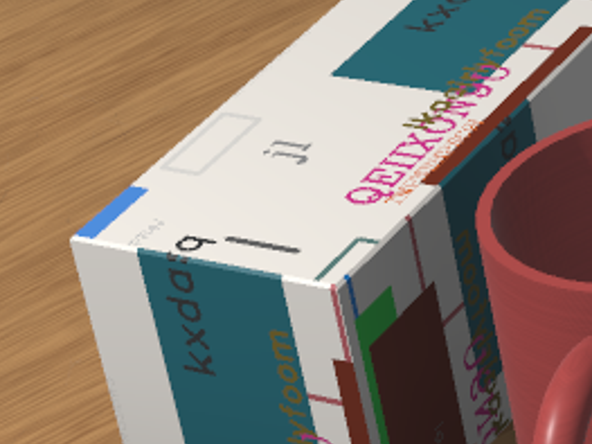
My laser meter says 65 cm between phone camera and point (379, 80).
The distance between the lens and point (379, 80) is 65 cm.
